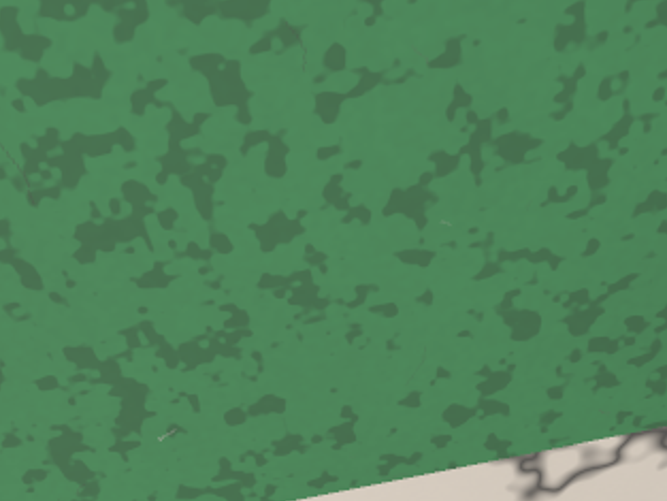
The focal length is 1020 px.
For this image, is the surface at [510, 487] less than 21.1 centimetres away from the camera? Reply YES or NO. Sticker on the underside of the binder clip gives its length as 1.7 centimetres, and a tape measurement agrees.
YES
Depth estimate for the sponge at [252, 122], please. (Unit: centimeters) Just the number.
5.9
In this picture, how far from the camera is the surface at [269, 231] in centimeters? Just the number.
6.4
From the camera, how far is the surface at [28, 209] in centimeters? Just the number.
6
